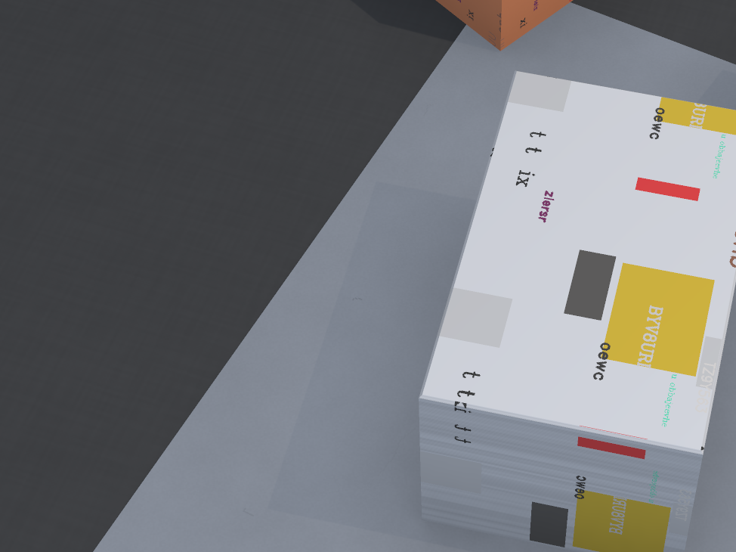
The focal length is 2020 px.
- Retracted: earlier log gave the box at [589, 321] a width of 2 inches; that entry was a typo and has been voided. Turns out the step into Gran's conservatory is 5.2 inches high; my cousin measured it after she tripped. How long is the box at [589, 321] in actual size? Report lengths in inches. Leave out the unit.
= 5.4
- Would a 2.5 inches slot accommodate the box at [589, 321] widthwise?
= no
